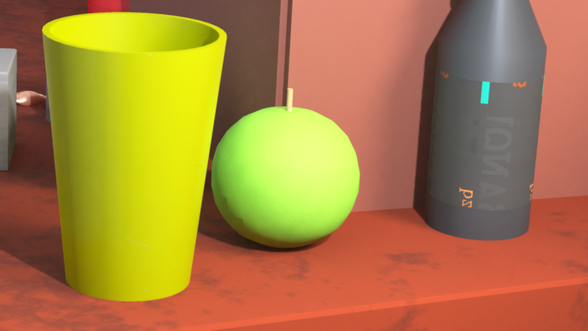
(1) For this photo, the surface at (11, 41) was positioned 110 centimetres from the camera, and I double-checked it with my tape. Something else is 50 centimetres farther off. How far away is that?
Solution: 160 centimetres.
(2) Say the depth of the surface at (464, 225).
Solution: 77.8 centimetres.
